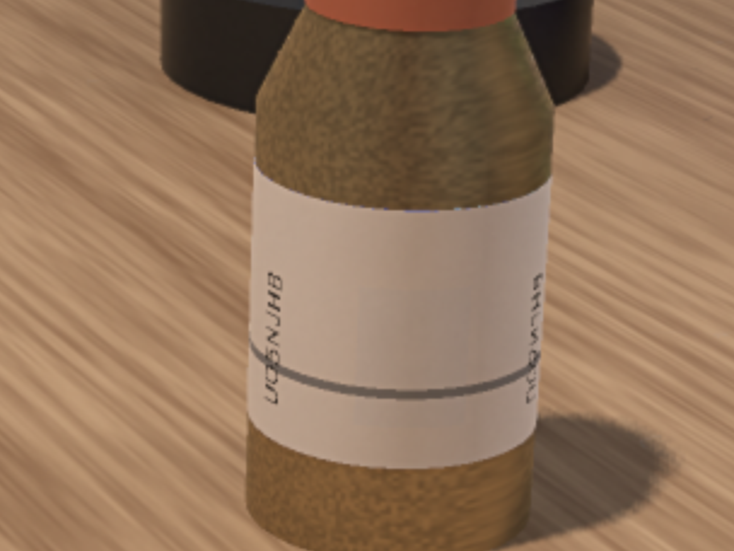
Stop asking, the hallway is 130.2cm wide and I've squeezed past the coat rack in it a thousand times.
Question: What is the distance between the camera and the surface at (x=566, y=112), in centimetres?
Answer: 66.8cm

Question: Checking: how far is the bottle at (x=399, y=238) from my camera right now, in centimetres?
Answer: 43.8cm

